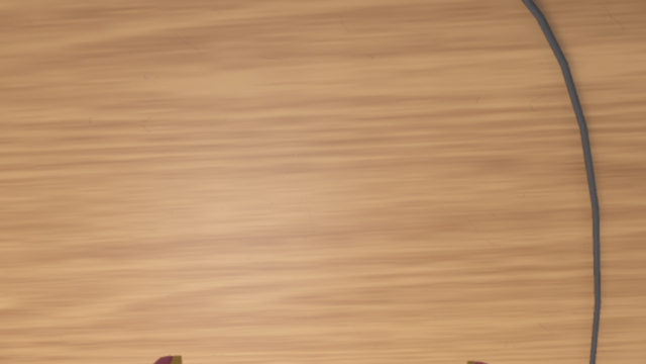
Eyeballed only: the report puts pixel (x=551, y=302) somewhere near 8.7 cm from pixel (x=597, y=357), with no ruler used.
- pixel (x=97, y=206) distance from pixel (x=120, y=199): 1.4 cm
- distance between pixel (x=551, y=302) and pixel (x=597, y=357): 6.2 cm
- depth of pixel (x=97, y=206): 27.6 cm
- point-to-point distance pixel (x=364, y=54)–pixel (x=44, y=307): 25 cm
